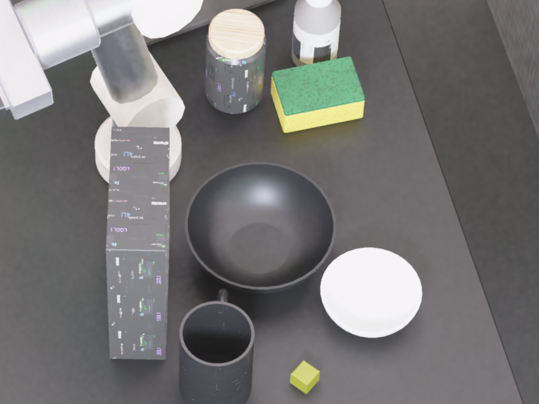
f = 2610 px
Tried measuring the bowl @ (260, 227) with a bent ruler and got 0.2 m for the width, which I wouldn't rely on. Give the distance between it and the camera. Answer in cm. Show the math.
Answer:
Real span ≈ 16.0 cm
Opposite edges: (185, 227), (335, 227)
Apparent span = 335 − 185 = 150 px
Depth = focal length × real span / apparent span = 2610 × 16.0 / 150 = 278.4 cm
